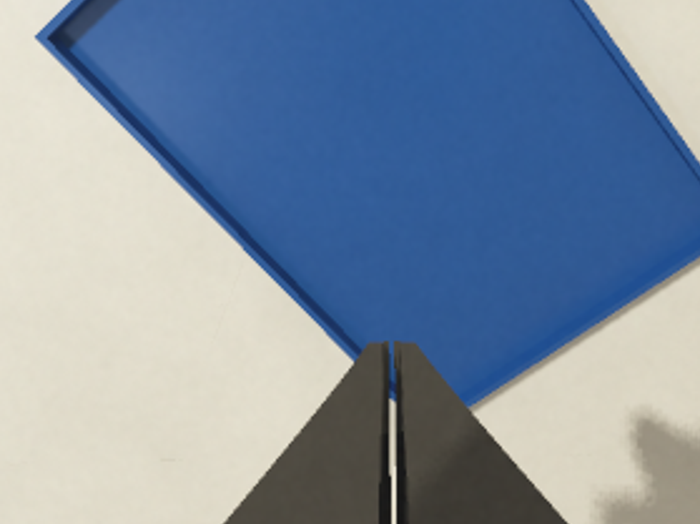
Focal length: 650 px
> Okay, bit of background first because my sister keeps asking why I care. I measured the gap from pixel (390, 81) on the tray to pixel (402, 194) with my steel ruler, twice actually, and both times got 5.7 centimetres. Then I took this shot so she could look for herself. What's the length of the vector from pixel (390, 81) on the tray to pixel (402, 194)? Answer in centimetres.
5.7
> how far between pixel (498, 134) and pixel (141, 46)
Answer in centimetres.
17.2
